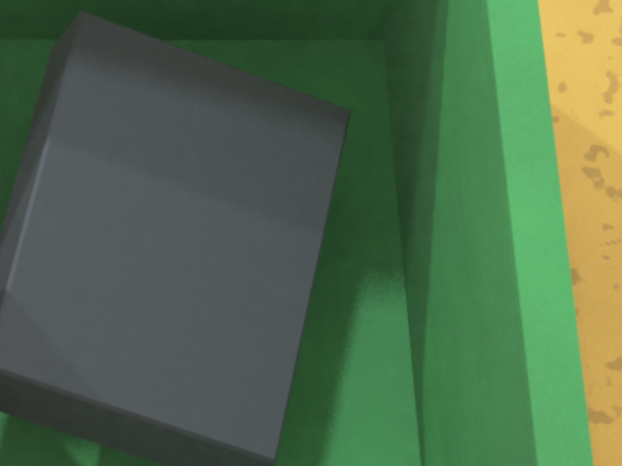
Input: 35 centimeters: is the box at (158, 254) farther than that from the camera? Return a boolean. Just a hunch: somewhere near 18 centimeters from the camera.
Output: True
